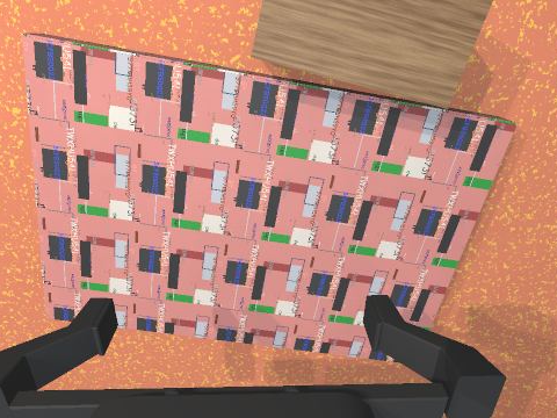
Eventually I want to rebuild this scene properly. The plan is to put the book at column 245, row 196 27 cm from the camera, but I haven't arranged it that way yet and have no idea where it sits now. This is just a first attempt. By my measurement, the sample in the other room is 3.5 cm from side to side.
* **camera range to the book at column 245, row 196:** 21 cm
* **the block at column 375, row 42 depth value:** 15 cm
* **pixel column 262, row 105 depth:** 19 cm
